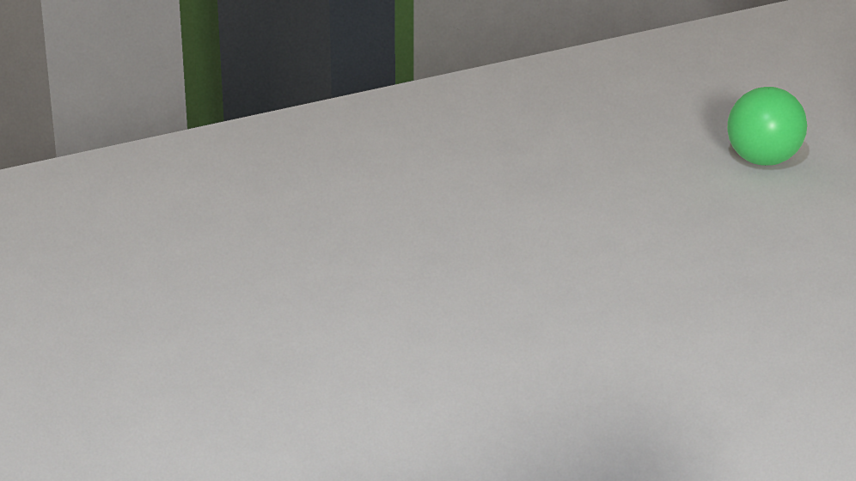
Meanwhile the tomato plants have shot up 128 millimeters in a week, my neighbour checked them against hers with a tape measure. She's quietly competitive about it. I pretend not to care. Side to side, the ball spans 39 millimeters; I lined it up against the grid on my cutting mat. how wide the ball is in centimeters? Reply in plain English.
3.9 cm, going by the figure you gave.

